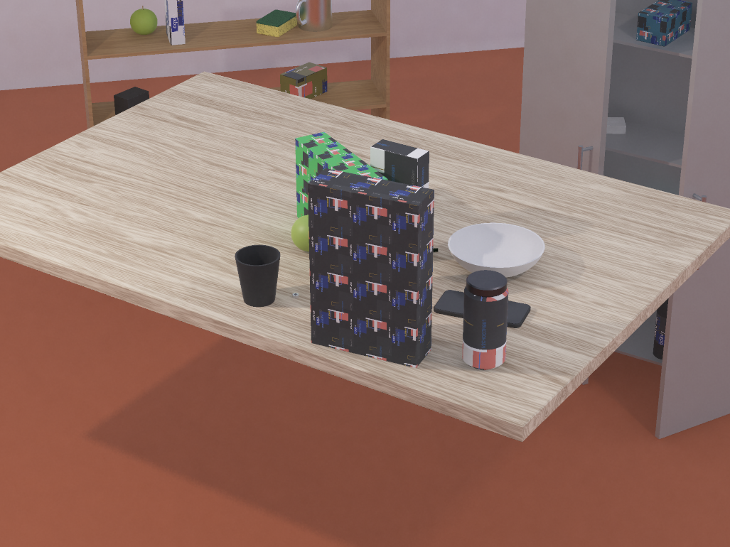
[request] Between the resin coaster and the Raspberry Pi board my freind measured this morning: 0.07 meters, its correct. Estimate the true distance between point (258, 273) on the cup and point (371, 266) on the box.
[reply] around 0.26 meters
